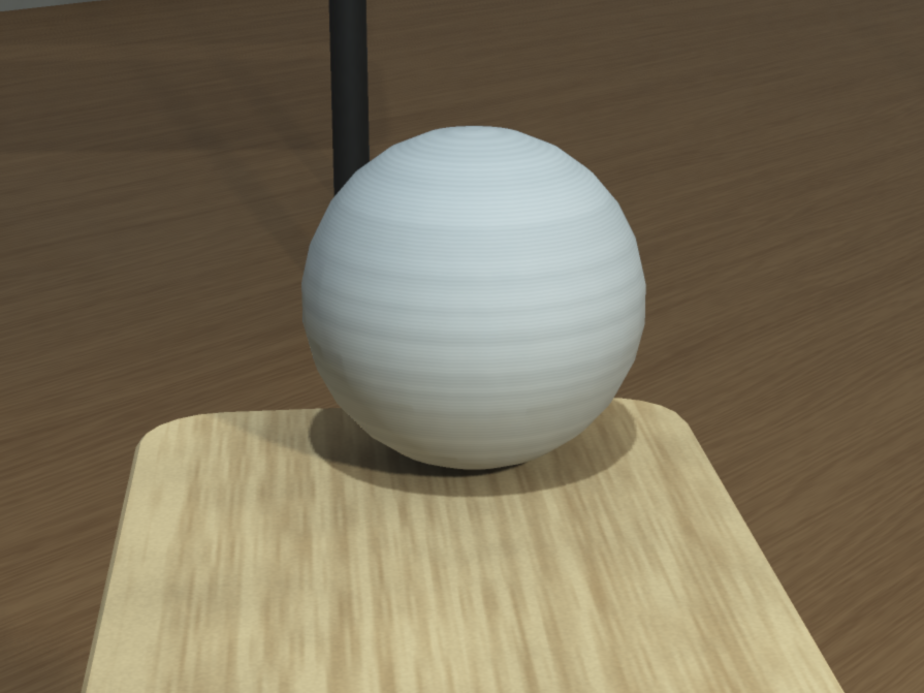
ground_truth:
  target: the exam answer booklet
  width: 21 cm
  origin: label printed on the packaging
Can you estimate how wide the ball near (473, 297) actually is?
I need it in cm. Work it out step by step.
Distance from the camera ≈ 35.4 cm
Opposite edges: (301, 297), (644, 297)
Size in the image = 644 - 301 = 343 px
Focal length ≈ 1880 px
Real size = distance from the camera * size in the image / focal length = 35.4 * 343 / 1880 = 6.5 cm
